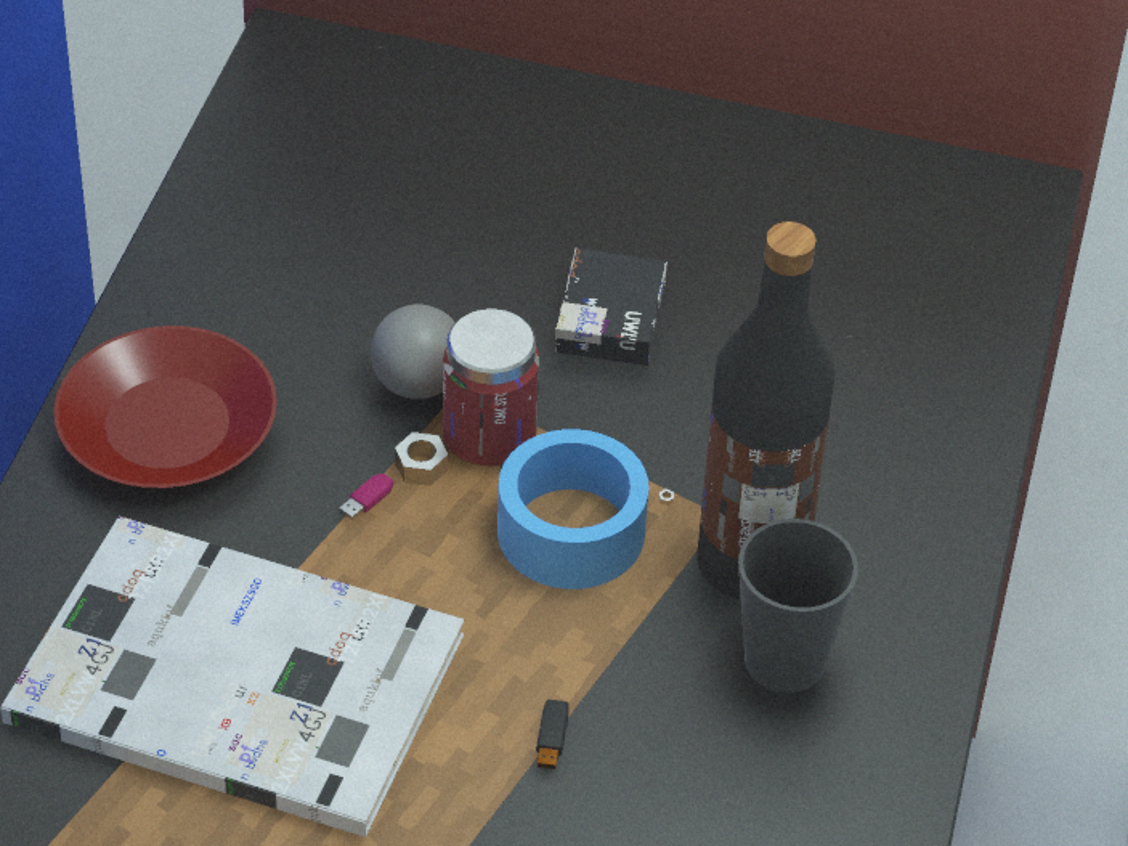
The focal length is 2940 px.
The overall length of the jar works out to 11 centimeters.
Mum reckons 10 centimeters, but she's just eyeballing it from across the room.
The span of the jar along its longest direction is 11 centimeters.
